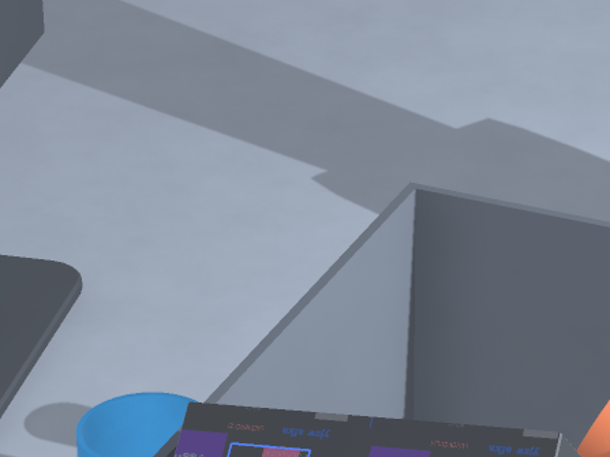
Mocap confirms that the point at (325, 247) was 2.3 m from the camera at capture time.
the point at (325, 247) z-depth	2.3 m
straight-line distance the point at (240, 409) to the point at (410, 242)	0.3 m
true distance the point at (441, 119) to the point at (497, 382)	0.7 m
